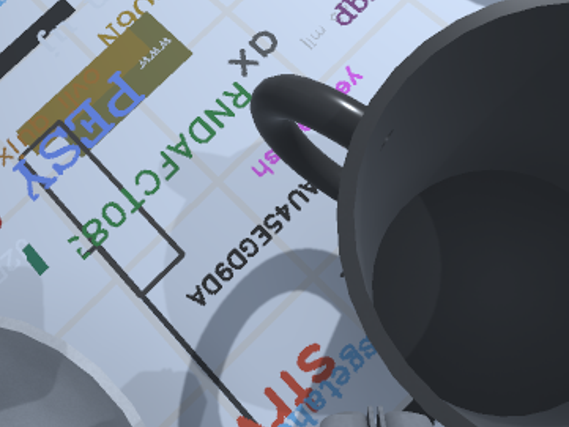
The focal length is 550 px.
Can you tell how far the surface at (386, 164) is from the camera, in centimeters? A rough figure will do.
Around 13 cm.
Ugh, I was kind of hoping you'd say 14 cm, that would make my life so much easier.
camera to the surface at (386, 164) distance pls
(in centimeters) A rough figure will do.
Around 13 cm.
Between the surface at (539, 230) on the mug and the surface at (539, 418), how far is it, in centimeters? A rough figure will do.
Around 6 cm.
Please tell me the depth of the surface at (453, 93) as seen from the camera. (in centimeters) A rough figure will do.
Around 12 cm.
